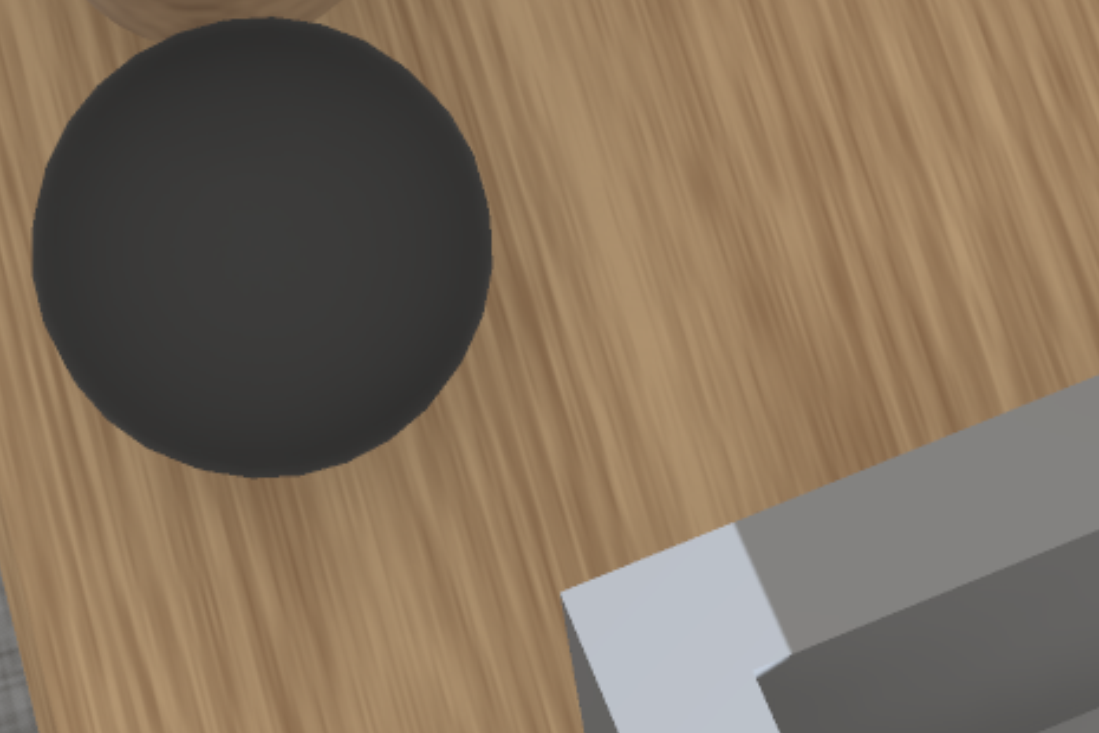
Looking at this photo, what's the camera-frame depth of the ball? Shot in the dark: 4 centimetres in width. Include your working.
Real span: about 4.1 cm
Edges: (34, 247), (490, 247)
Apparent span = 490 - 34 = 456 px
Focal length: about 3680 px
Distance = focal length * real span / apparent span = 3680 * 4.1 / 456 = 33.1 cm
